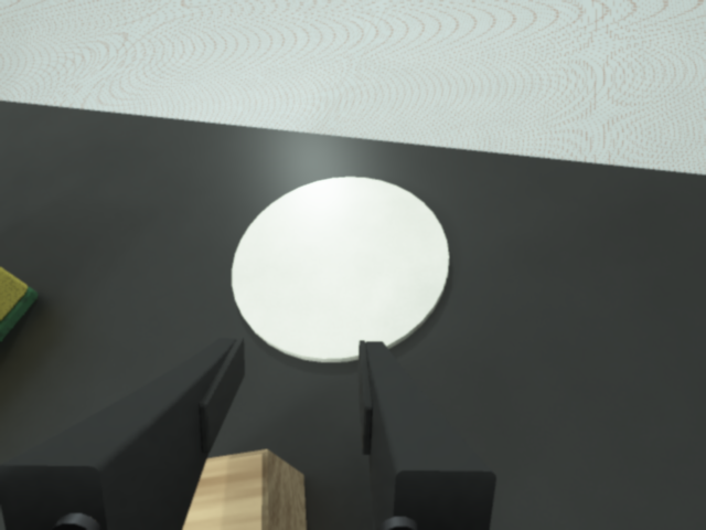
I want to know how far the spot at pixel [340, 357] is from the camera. 169 millimeters
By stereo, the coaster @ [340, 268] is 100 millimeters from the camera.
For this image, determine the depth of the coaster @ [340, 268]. 100 millimeters
